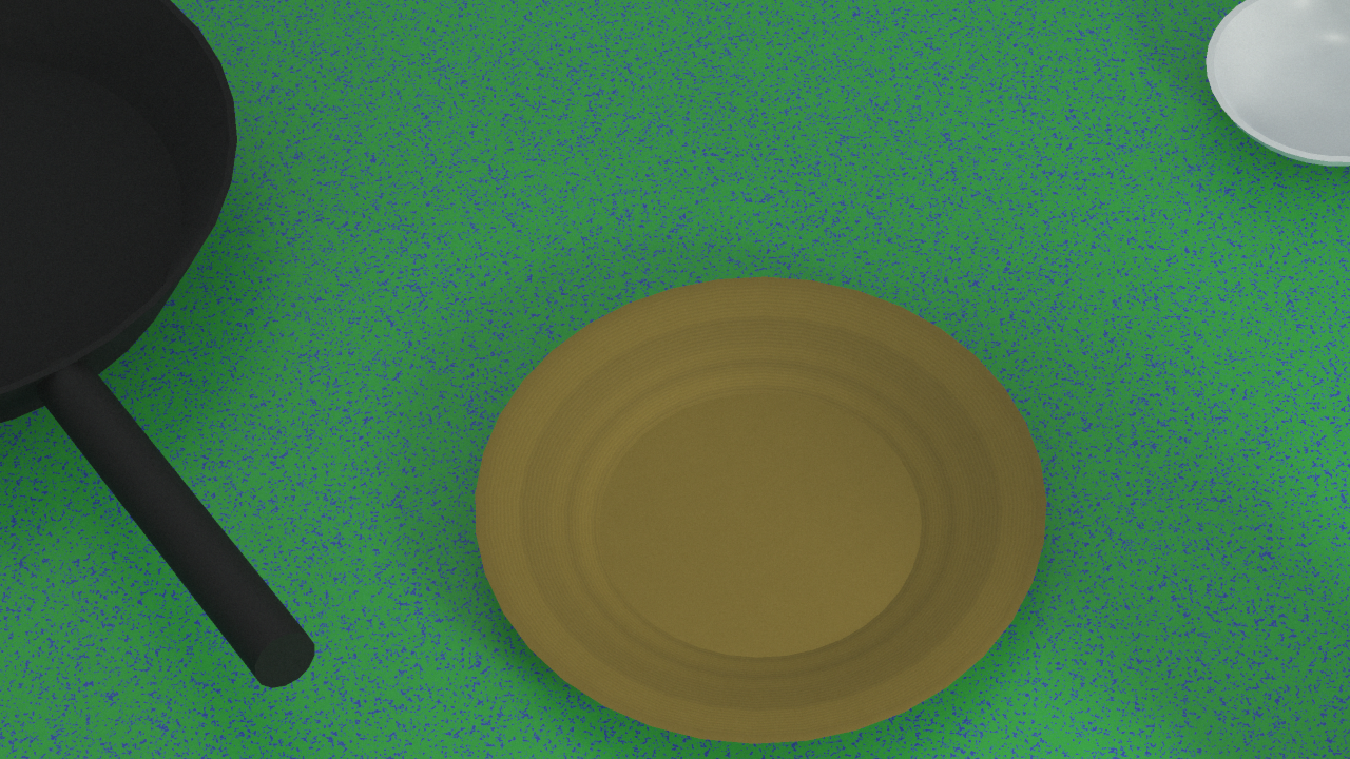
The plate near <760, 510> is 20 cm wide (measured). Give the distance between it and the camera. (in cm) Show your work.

Real span = 20.0 cm (given)
Edge pixels: (476, 510), (1045, 510)
Span in the image = 1045 - 476 = 569 px
Focal length ≈ 3070 px
Distance = focal length · real span / span in the image = 3070 · 20.0 / 569 = 107.9 cm
